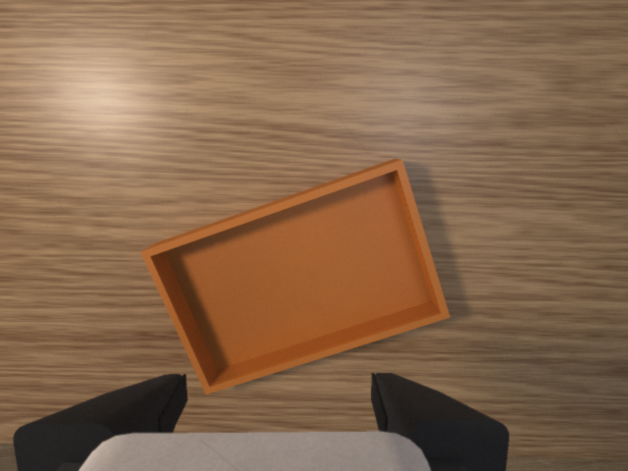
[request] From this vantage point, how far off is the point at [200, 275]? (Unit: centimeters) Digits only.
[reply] 30.5
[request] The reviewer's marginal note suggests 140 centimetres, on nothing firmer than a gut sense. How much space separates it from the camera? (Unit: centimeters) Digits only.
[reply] 30.5
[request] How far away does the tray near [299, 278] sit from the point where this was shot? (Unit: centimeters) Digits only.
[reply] 30.5
